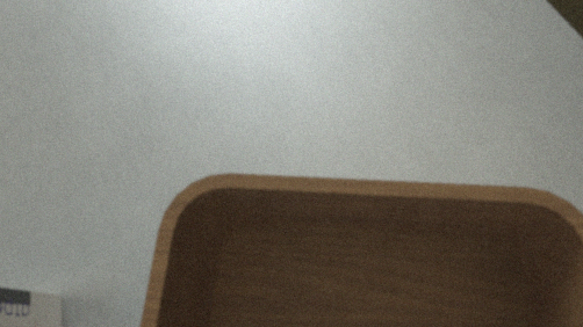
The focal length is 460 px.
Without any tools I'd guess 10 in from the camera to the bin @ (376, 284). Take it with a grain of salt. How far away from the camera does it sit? Roughly 6.8 in from the viewpoint.
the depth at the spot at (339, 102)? That's 8.1 in.
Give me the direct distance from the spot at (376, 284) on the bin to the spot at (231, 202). Straight line: 2.5 in.
